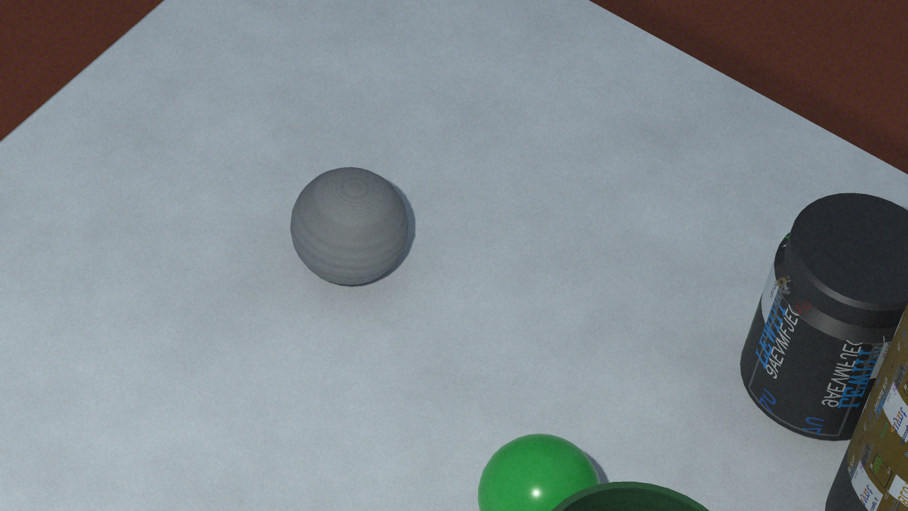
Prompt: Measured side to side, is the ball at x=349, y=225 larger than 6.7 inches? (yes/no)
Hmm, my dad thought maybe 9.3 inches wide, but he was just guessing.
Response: no

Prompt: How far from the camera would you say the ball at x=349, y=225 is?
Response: In camera coordinates, the ball at x=349, y=225 has a depth of 43.3 inches.

